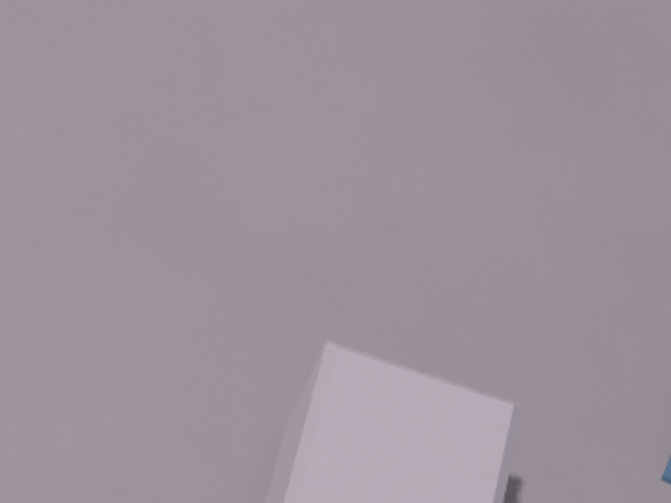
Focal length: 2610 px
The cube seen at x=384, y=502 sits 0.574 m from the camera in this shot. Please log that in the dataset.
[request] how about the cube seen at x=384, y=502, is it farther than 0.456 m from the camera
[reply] Yes.
